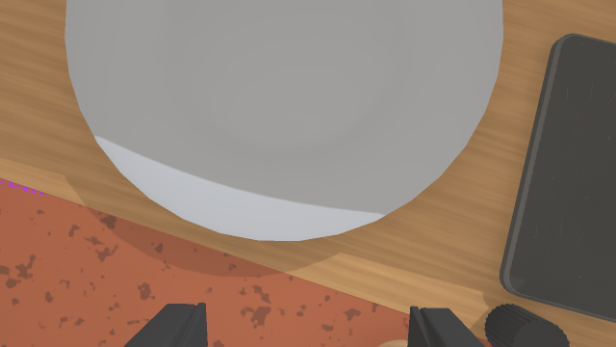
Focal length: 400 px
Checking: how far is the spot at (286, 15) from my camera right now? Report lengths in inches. 8.5
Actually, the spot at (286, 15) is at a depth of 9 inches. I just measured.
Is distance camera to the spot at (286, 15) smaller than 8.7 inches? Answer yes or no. no
